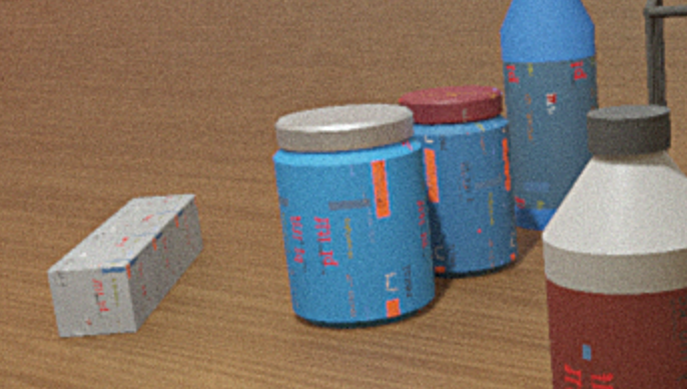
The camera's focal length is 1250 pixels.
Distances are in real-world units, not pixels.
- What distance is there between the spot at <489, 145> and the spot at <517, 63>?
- ~4.6 inches.
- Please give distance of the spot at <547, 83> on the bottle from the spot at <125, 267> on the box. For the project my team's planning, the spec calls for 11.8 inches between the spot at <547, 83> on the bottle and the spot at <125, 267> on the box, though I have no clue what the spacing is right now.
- ~12 inches.
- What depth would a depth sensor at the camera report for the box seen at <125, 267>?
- ~28.6 inches.
